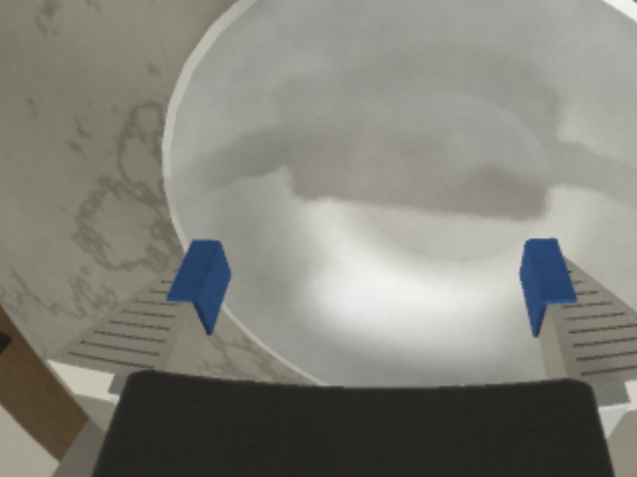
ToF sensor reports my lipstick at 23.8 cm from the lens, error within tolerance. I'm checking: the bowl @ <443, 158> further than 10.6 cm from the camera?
Yes.
